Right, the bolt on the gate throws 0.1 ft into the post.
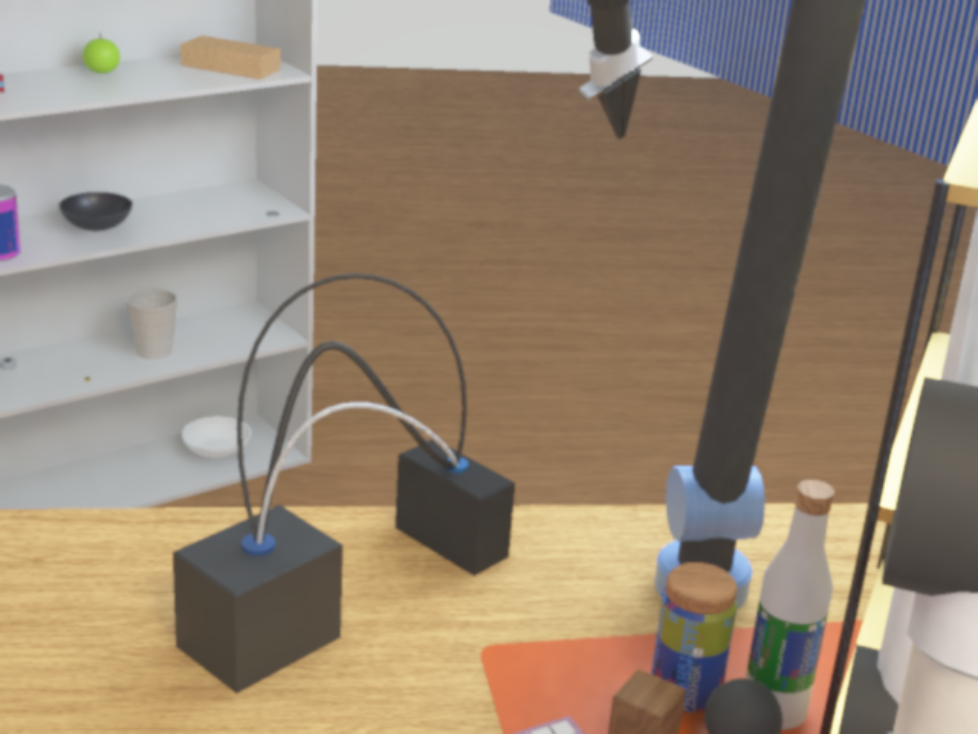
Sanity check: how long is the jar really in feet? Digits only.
0.4

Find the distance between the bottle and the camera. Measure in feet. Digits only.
4.1

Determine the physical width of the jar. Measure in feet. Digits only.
0.2

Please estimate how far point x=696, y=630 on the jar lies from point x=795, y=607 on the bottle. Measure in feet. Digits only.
0.3

